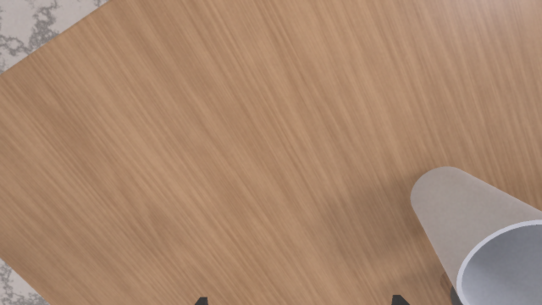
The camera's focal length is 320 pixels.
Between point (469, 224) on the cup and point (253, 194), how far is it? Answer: 6.3 inches
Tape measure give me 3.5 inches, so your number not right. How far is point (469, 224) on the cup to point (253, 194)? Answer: 3.5 inches
